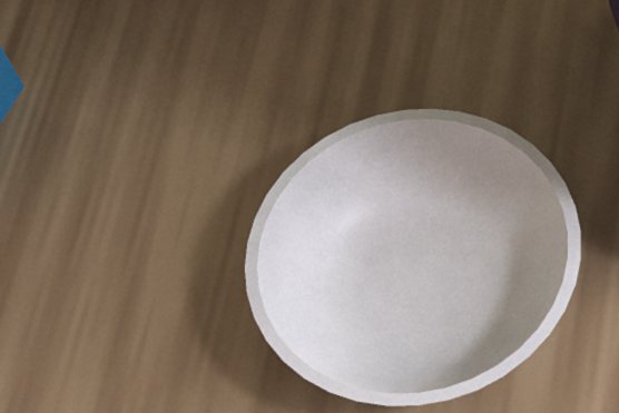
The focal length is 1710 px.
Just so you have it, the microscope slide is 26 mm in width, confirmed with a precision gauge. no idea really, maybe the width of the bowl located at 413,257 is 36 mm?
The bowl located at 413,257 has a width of 80 mm.
